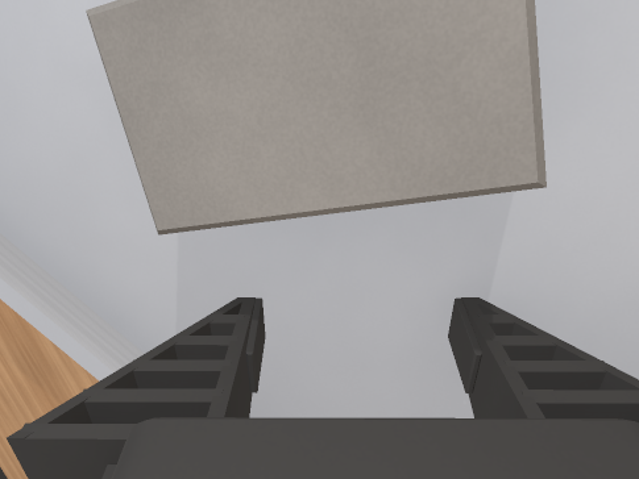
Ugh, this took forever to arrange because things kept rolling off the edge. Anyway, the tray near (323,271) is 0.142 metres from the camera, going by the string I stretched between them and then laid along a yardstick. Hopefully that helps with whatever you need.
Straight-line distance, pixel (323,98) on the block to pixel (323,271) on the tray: 0.065 metres.
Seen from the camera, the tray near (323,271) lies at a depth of 0.142 metres.
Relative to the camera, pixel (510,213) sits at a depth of 0.122 metres.
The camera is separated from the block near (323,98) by 0.087 metres.
